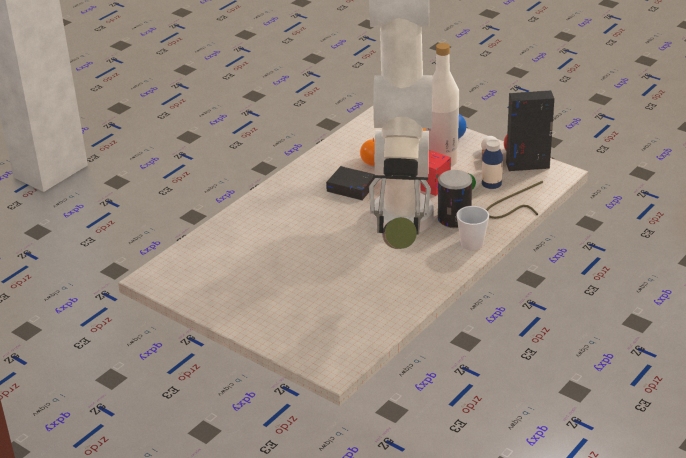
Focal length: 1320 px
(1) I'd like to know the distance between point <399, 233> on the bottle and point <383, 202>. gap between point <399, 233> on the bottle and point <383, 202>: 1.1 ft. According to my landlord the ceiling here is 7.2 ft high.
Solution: 1.1 ft
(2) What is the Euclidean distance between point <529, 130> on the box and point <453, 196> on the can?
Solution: 0.8 ft
